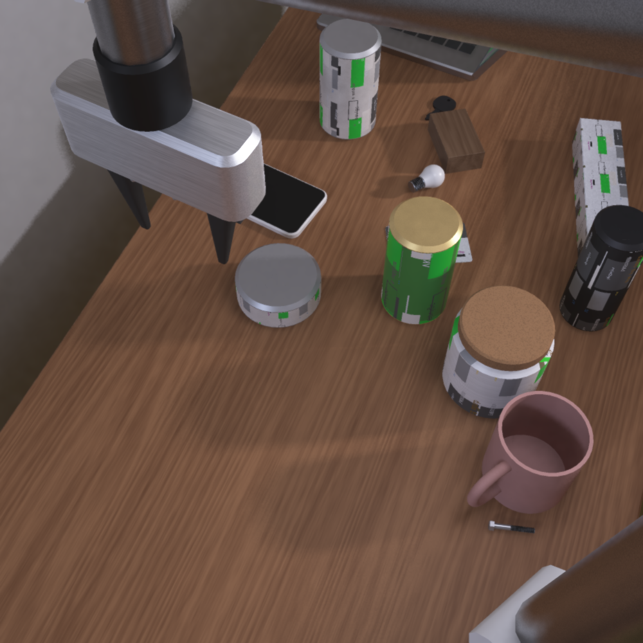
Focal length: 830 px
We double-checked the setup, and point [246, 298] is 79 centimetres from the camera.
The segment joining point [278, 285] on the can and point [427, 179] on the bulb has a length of 22 centimetres.
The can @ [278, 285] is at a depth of 80 centimetres.
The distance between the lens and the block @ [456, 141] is 92 centimetres.
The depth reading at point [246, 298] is 79 centimetres.
